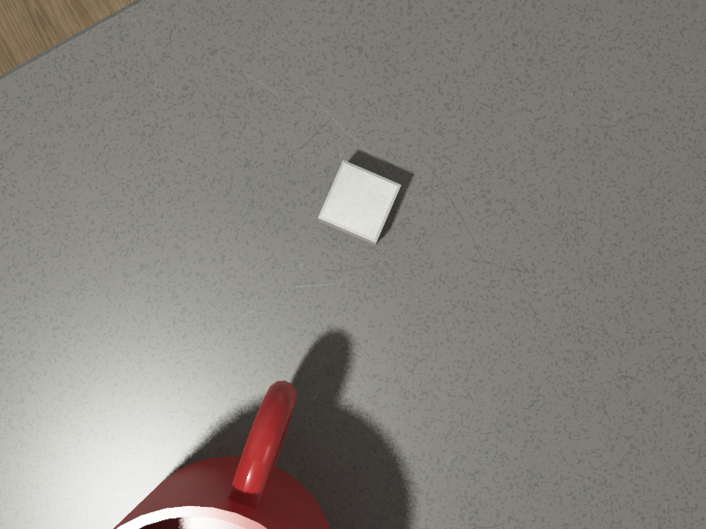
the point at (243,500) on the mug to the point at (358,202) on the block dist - 12.6 centimetres
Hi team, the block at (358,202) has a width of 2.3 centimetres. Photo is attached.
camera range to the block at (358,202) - 44.7 centimetres
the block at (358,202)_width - 2.3 centimetres
